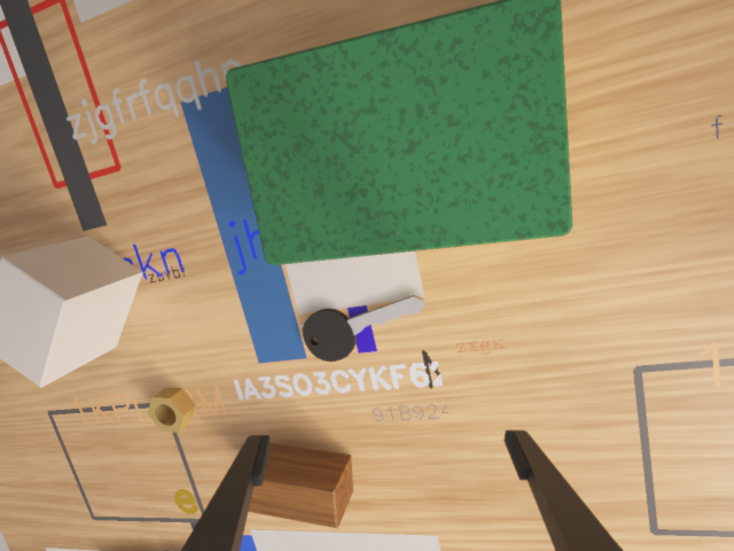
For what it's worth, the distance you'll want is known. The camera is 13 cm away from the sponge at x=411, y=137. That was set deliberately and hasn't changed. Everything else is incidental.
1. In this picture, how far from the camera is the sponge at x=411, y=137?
13 cm
